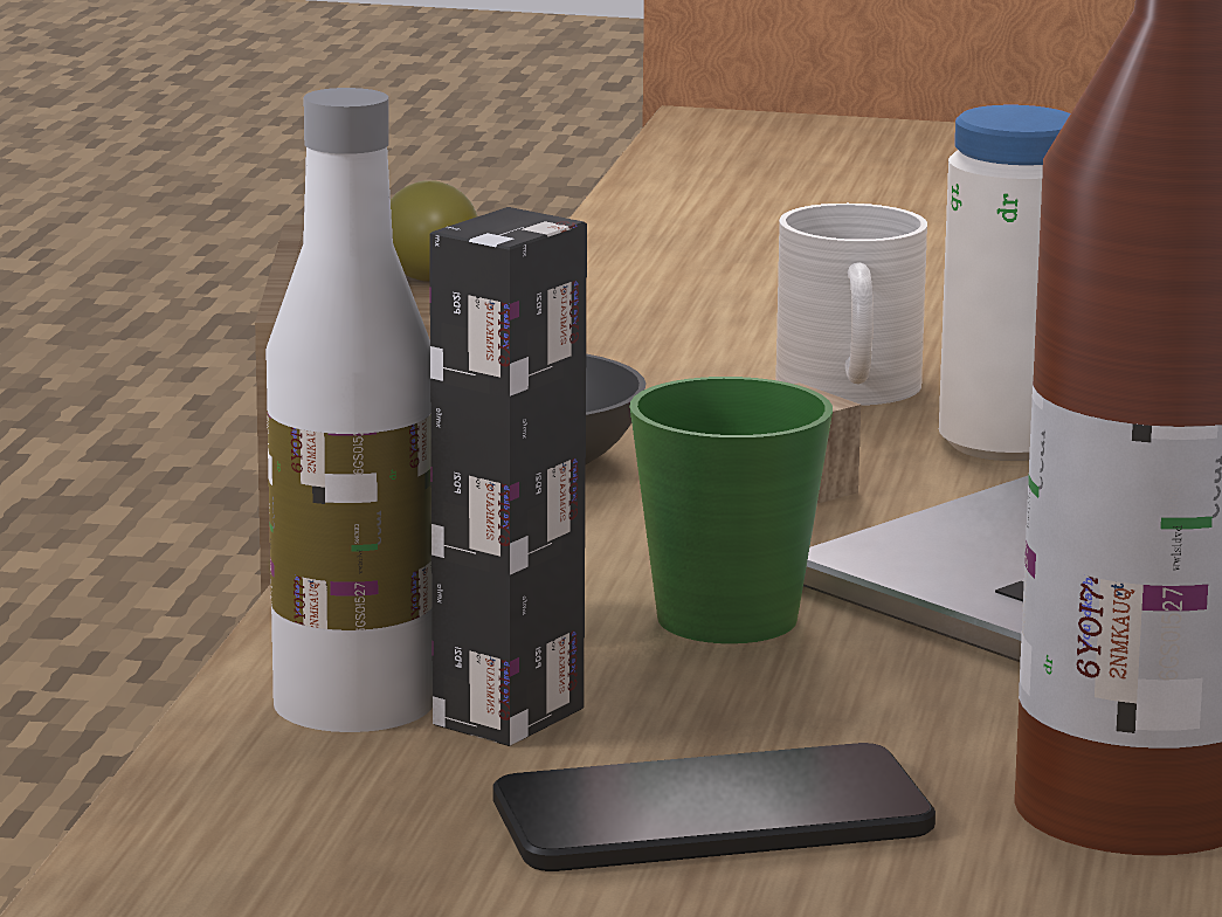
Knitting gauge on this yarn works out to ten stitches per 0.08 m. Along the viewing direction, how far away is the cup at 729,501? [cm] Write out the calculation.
Physical size ≈ 11.1 cm
Edge pixels: (731, 377), (731, 642)
Apparent size = 642 − 377 = 265 px
Focal length ≈ 3830 px
Depth = focal length × physical size / apparent size = 3830 × 11.1 / 265 = 160.4 cm
